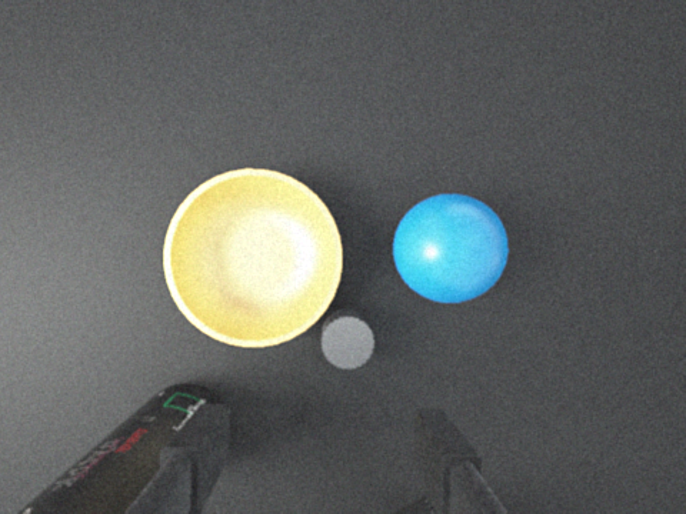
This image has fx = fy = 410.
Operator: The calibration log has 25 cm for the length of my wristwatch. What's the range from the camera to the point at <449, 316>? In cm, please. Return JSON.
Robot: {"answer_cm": 24.6}
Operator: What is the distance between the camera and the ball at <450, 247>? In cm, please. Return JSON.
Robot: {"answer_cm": 18.8}
